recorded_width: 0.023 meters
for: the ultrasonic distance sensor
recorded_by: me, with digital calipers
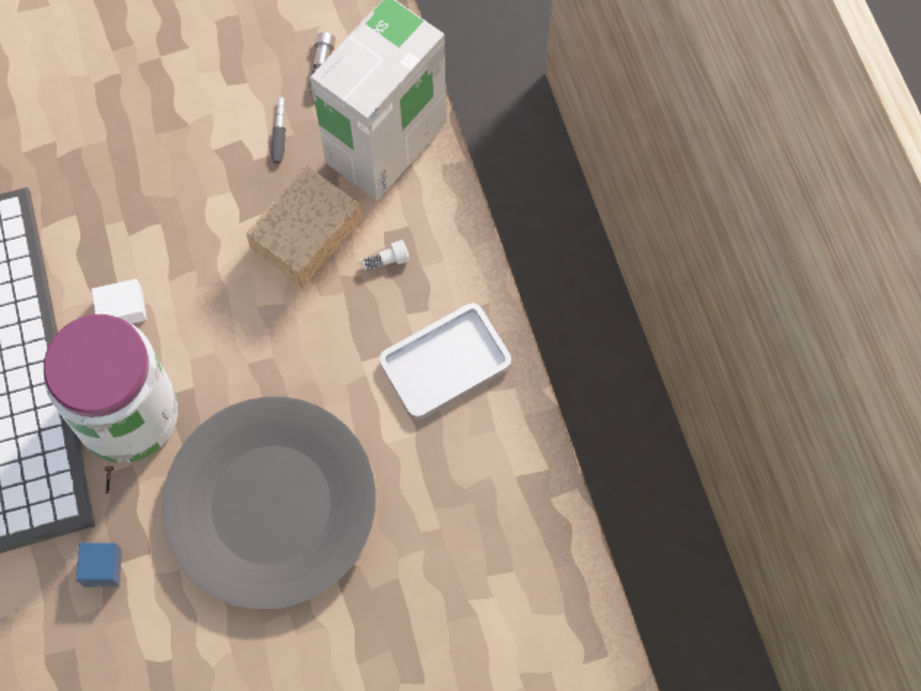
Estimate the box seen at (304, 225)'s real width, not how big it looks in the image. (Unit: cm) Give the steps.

Distance ≈ 140.5 cm
Opposite edges: (272, 262), (337, 187)
Apparent span = √((337 − 272)² + (262 − 187)²) = 99 px
Focal length ≈ 1680 px
True span = distance × apparent span ÷ focal length = 140.5 × 99 ÷ 1680 = 8.3 cm
